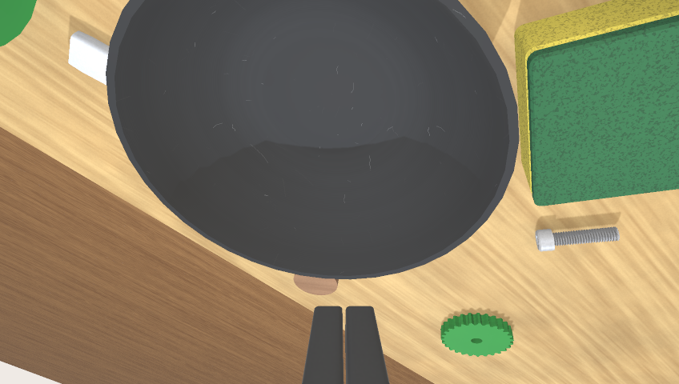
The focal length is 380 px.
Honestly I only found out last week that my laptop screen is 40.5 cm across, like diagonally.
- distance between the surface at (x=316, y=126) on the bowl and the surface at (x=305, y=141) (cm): 1.1
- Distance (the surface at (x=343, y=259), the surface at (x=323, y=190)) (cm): 3.9
